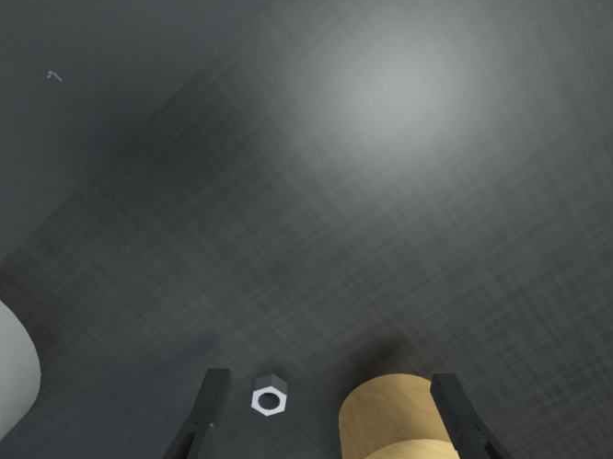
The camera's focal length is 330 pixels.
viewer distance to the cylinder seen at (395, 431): 13.7 cm
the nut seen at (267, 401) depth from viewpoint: 16.6 cm
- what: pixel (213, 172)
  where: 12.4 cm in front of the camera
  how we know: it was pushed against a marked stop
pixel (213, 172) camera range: 12.4 cm
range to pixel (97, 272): 13.7 cm
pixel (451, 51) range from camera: 11.2 cm
